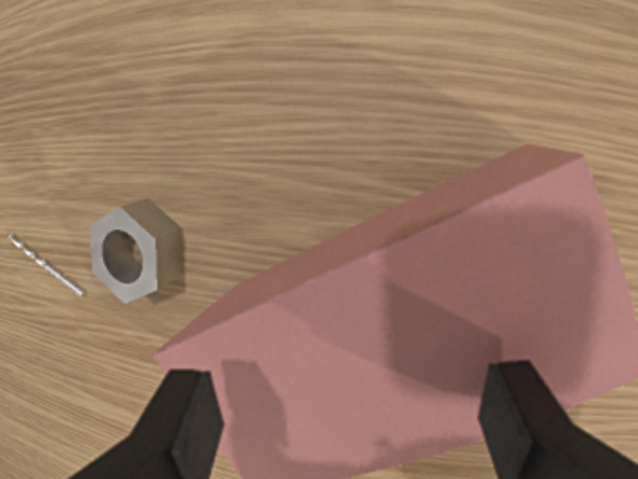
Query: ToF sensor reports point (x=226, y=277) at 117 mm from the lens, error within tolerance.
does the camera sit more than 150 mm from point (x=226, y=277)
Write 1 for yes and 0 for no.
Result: 0
